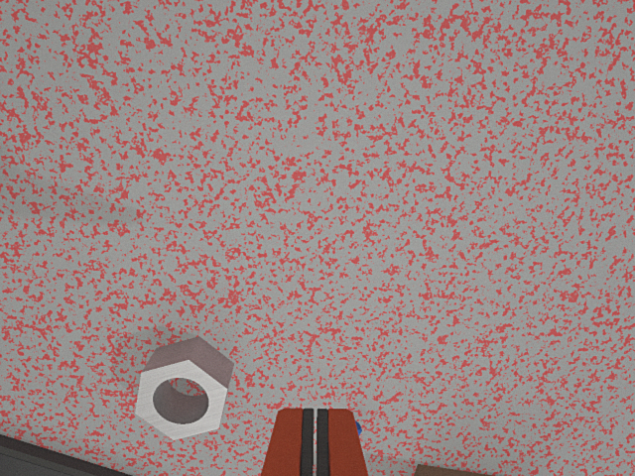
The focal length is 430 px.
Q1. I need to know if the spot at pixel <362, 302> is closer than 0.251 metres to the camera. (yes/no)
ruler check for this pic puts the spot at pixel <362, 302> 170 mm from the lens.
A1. yes

